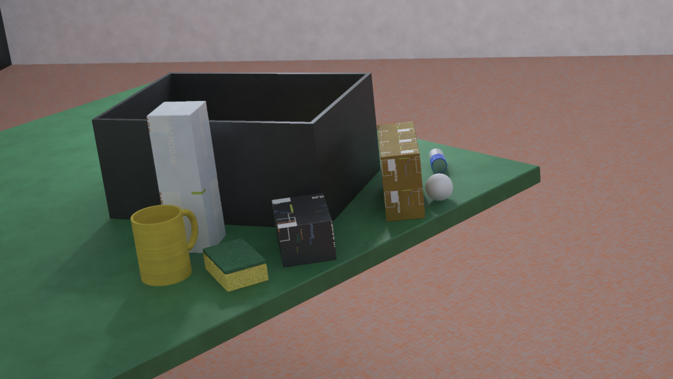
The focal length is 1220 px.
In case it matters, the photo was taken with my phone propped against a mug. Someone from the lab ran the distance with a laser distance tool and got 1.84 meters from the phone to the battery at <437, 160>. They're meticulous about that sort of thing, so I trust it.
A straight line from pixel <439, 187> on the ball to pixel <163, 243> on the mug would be 0.41 meters long.
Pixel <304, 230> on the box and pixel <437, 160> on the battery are 0.35 meters apart.
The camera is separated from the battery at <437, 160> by 1.84 meters.
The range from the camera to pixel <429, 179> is 1.73 meters.
